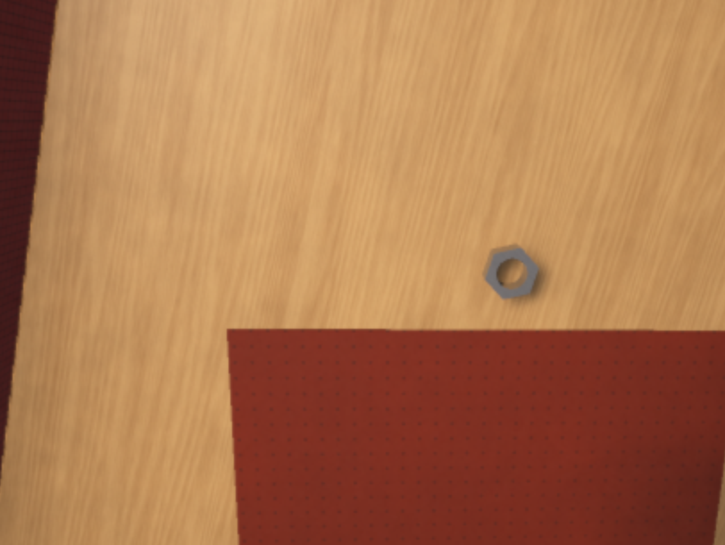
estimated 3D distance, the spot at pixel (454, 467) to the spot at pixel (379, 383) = 0.069 m
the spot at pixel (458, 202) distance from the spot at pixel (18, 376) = 0.258 m
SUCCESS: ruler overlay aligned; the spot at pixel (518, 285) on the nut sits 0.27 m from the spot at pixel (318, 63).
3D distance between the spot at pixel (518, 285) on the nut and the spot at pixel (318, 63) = 0.27 m
